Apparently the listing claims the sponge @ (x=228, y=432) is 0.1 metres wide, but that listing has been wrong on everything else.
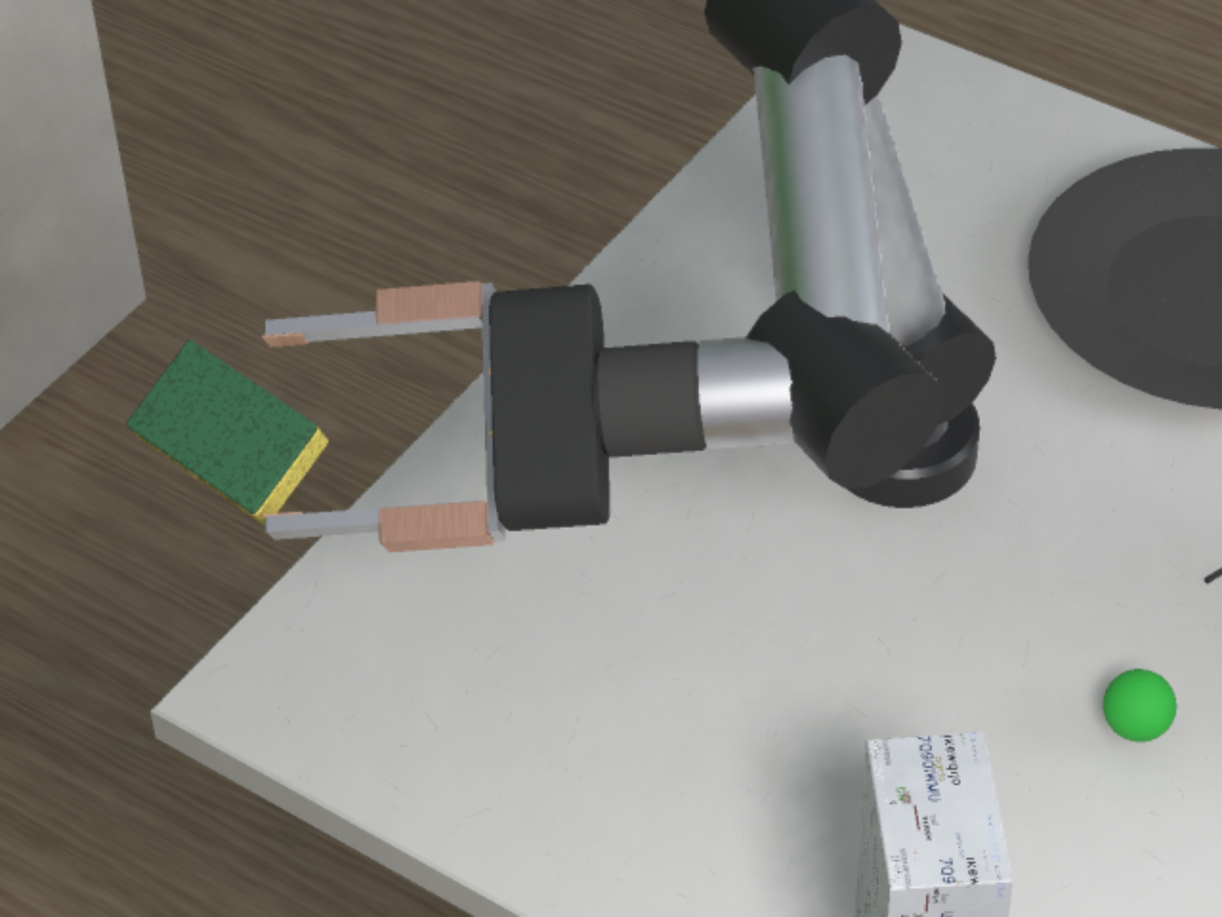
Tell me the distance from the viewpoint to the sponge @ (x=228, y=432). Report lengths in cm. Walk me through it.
Physical size ~ 5.7 cm
Edges: (196, 476), (258, 387)
Size in pixels = sqrt((258 - 196)**2 + (476 - 387)**2) = 108 px
Focal length ~ 3000 px
Distance from the camera = focal length * physical size / size in pixels = 3000 * 5.7 / 108 = 158.3 cm
